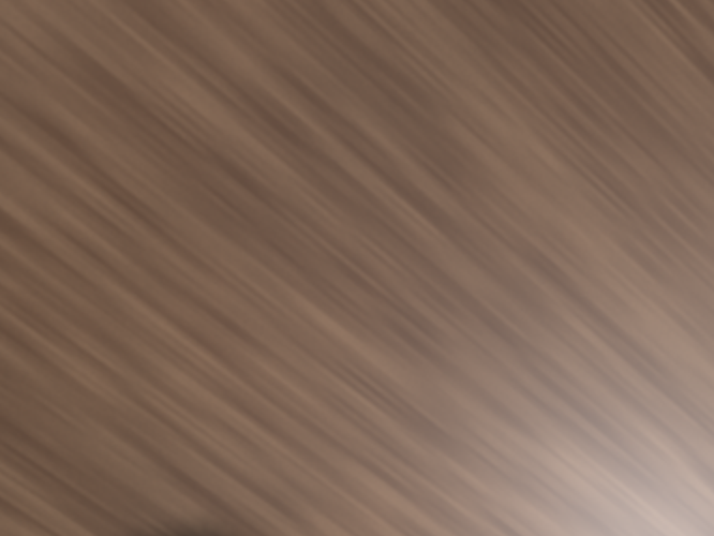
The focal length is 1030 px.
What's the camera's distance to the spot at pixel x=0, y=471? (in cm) 18.7 cm
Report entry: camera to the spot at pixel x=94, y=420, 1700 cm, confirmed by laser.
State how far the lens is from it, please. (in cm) About 19.1 cm, going by the photo. Is 1700 cm a typo?
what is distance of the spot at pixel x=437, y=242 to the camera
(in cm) 20.7 cm
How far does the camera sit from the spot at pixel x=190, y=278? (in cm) 19.3 cm
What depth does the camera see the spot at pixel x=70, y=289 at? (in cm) 18.7 cm
